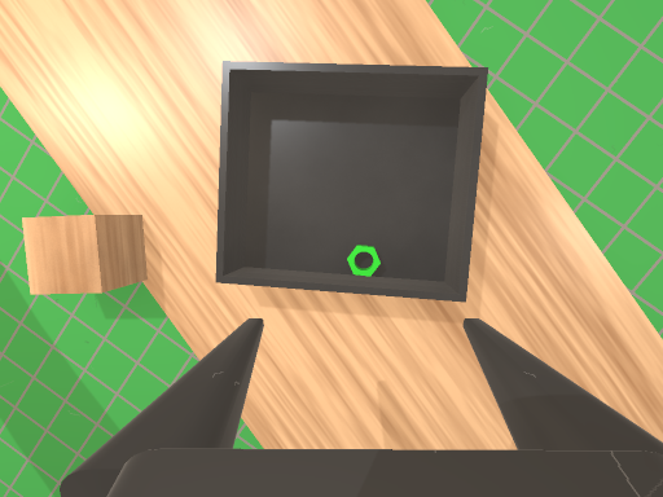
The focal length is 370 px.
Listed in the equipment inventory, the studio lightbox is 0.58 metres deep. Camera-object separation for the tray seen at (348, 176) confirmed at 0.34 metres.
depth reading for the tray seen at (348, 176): 0.34 metres
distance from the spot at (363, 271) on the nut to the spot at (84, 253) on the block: 0.23 metres
